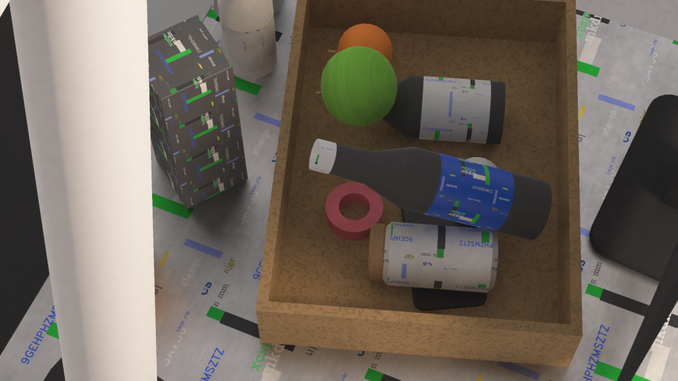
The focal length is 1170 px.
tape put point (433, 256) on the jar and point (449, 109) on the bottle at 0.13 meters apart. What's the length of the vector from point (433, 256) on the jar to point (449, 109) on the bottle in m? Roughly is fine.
0.13 meters.
